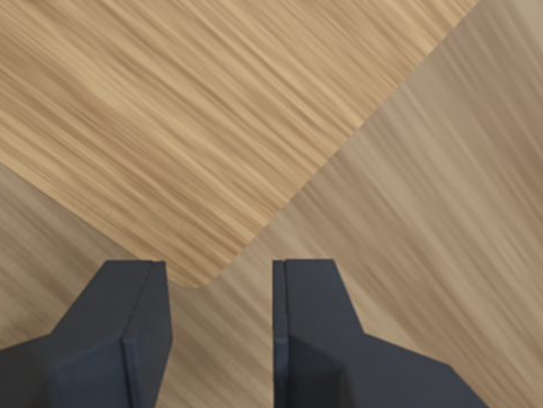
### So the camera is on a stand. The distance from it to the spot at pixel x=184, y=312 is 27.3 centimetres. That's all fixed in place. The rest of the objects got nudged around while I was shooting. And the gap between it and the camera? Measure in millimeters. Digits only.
273

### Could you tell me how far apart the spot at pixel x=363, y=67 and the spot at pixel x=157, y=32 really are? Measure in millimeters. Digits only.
89

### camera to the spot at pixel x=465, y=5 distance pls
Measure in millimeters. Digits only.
218

